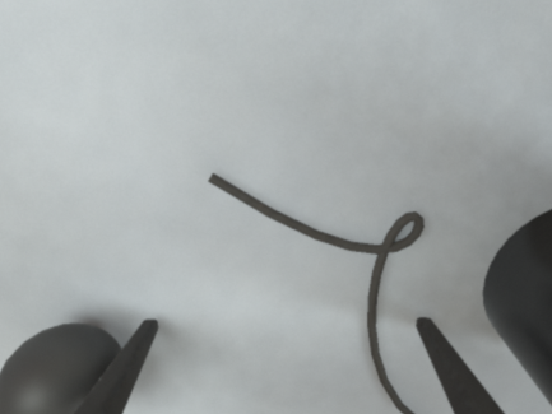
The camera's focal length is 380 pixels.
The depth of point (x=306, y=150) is 5 inches.
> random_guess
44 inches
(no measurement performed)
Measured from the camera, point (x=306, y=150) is 5 inches away.
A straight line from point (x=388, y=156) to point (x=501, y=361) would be 4 inches long.
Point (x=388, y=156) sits 5 inches from the camera.
